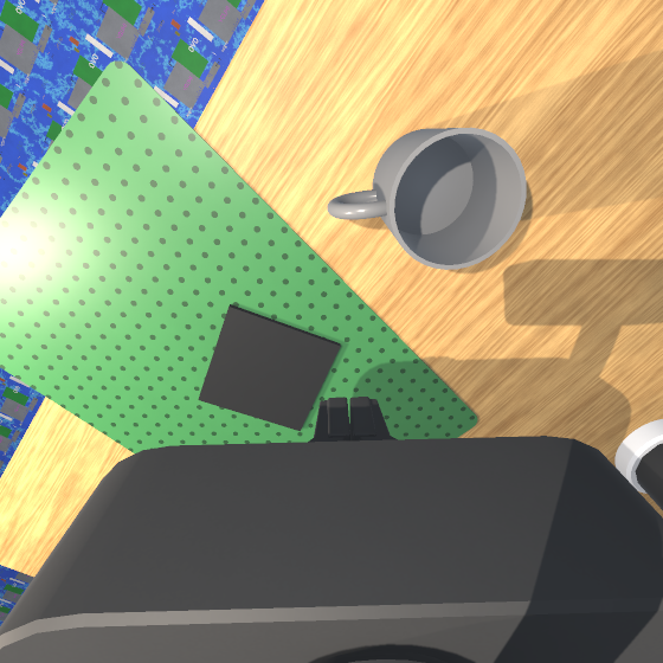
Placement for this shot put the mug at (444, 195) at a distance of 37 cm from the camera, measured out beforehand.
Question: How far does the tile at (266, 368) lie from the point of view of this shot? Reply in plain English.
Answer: The camera sees the tile at (266, 368) at a depth of 44 cm.

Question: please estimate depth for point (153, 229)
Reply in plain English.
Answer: The depth of point (153, 229) is 37.9 cm.

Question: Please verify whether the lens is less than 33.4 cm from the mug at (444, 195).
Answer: no

